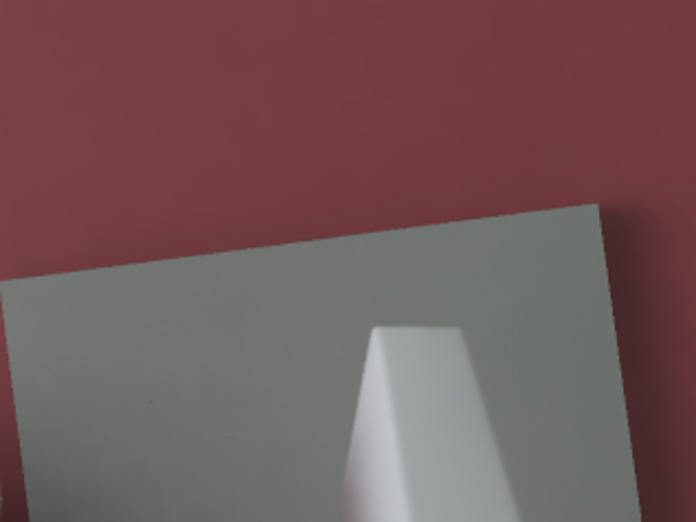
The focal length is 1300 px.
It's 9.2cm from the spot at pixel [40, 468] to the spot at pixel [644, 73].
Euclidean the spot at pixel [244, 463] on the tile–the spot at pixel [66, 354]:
2.6cm
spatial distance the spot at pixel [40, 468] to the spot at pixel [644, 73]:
9.2cm
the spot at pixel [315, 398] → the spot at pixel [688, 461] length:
5cm
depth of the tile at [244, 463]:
16.1cm
